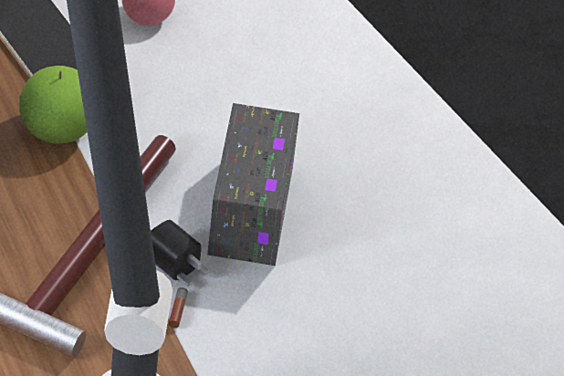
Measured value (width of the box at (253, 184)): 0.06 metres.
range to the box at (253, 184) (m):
2.38
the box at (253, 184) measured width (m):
0.06
